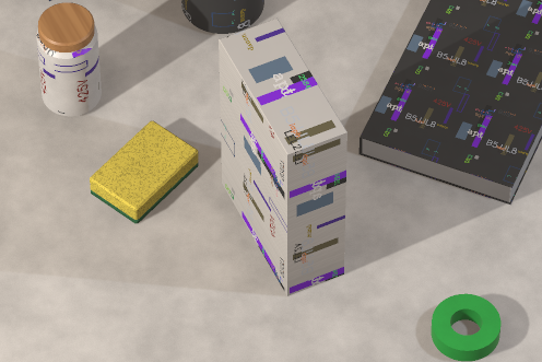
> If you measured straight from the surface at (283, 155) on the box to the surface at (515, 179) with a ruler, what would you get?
Roughly 33 centimeters.
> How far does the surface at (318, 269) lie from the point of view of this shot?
Roughly 339 centimeters.
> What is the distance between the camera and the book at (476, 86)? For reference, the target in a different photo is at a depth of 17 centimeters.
Roughly 352 centimeters.
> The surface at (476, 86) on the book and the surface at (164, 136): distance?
Roughly 33 centimeters.
